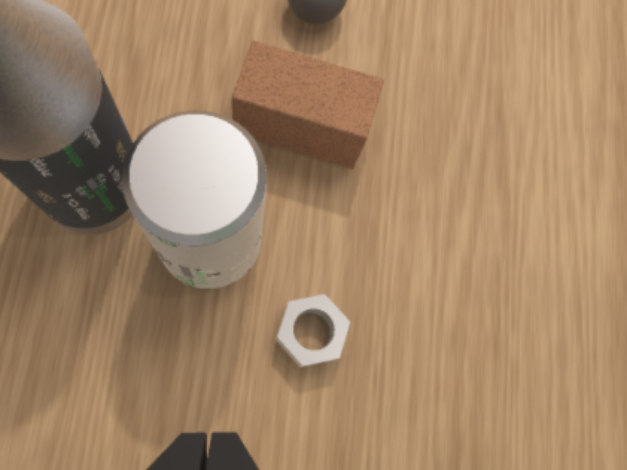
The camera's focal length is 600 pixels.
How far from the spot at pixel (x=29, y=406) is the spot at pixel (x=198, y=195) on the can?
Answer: ~187 mm
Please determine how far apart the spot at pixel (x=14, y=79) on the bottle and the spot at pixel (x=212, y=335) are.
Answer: ~200 mm
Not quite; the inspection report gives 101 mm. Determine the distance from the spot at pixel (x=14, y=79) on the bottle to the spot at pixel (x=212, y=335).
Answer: 101 mm
